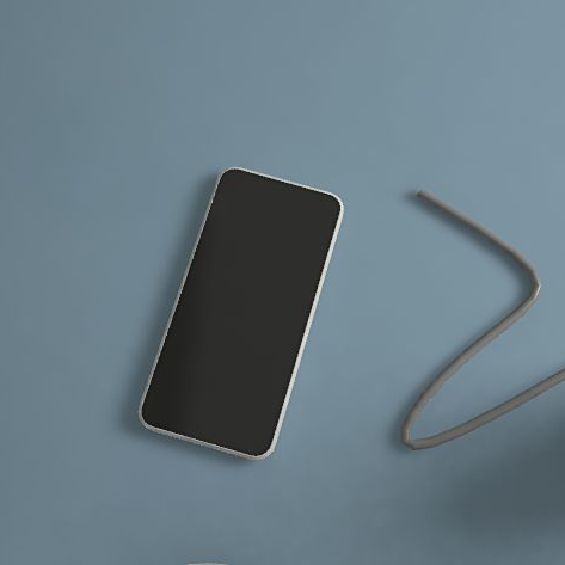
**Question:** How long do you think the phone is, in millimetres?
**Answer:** About 159 mm.

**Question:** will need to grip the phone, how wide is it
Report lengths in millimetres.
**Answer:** That'd be about 76 mm.

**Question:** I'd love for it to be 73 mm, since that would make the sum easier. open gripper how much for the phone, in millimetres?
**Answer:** Looks like 76 mm.

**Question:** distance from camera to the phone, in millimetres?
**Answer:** Somewhere near 444 mm.

